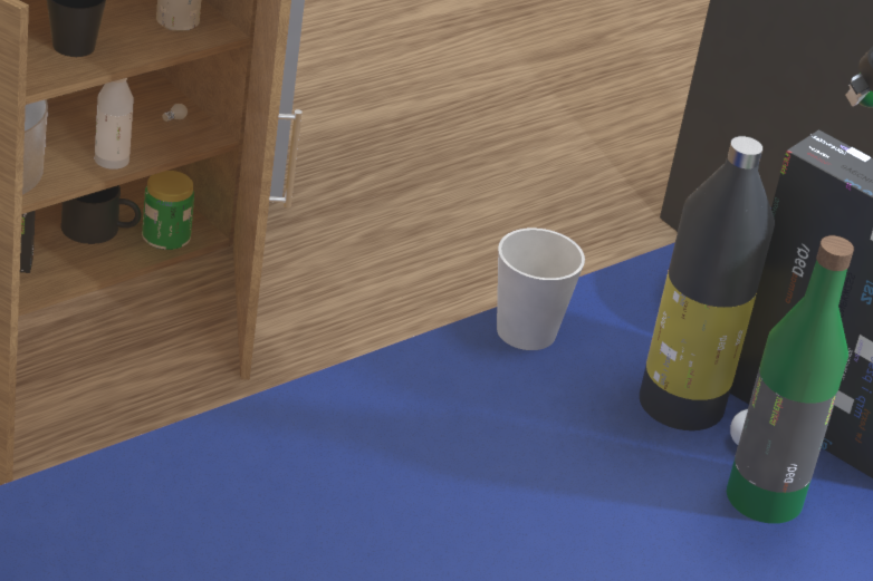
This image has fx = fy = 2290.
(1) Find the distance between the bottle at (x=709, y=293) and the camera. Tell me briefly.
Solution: About 2.16 m from the camera.
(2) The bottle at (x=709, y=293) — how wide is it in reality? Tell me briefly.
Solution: Roughly 0.09 m.
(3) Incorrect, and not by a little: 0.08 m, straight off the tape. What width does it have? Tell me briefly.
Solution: Using the given value, 0.08 m.
